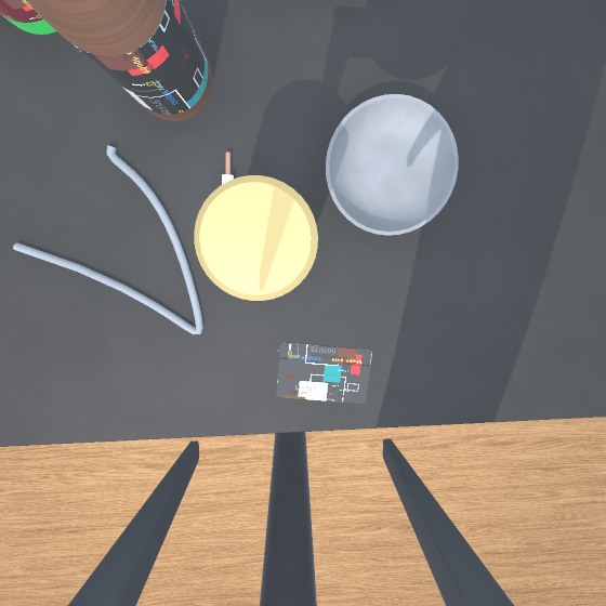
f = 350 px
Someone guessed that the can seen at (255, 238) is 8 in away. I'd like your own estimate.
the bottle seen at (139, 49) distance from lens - 7 in.
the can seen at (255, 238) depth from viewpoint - 7 in.
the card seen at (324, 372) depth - 13 in.
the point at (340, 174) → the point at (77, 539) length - 65 in.
